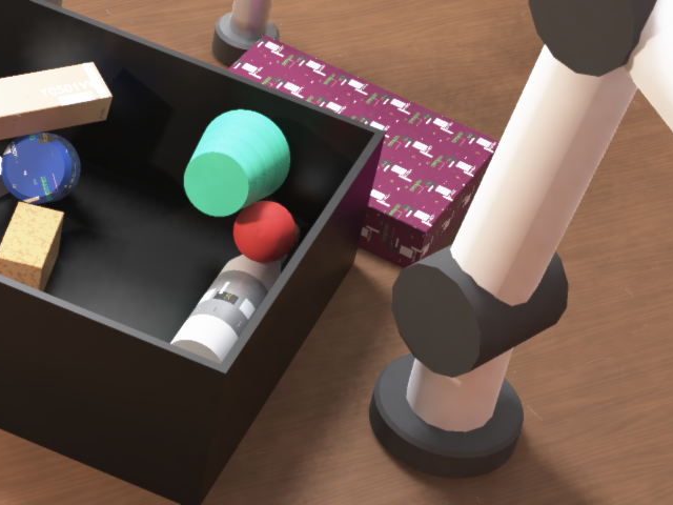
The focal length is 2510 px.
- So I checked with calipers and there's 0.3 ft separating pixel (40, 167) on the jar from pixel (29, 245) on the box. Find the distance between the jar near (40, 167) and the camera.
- 8.3 ft
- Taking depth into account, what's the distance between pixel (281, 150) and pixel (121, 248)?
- 0.7 ft
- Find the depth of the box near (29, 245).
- 8.2 ft
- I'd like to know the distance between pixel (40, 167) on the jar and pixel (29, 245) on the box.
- 0.3 ft
